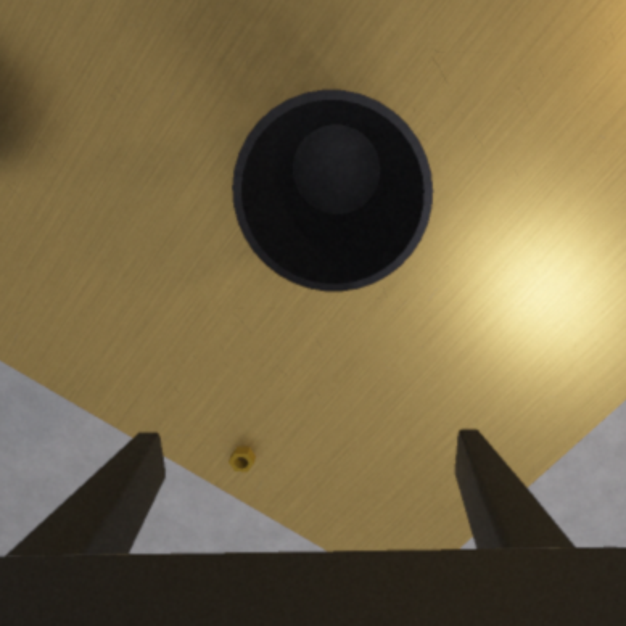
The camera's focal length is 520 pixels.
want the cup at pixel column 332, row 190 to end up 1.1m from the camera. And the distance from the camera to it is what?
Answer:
The depth of the cup at pixel column 332, row 190 is 0.247m.
